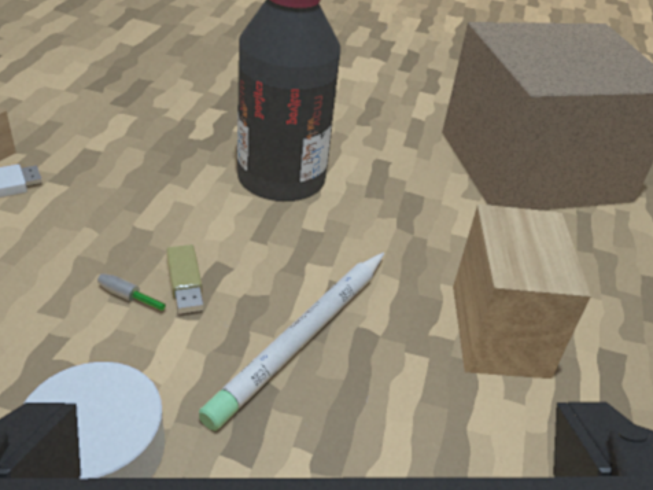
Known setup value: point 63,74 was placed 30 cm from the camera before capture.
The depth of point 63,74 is 30 cm.
